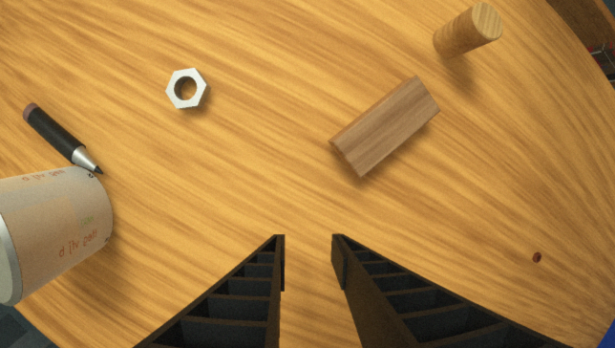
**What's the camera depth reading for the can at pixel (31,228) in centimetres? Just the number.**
10.5

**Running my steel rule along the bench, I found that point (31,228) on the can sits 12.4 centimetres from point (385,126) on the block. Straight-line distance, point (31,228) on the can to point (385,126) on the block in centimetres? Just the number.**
12.4

